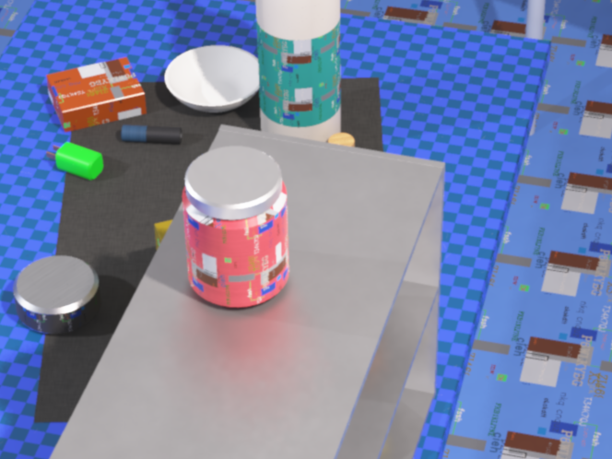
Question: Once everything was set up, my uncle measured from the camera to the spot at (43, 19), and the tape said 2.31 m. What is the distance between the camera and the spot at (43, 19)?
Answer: 2.31 m

